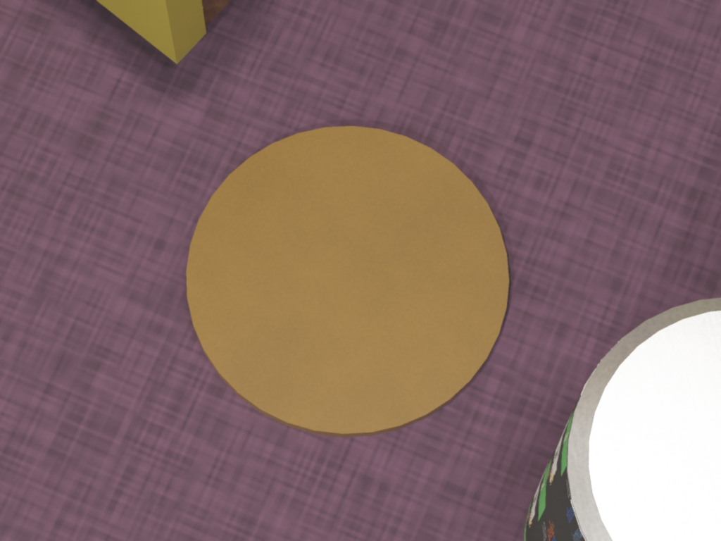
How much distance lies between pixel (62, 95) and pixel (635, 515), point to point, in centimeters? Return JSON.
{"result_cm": 22.4}
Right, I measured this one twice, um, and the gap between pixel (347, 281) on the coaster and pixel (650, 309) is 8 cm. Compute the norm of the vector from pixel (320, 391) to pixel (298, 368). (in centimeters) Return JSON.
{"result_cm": 0.8}
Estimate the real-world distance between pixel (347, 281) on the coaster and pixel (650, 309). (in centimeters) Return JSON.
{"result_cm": 8}
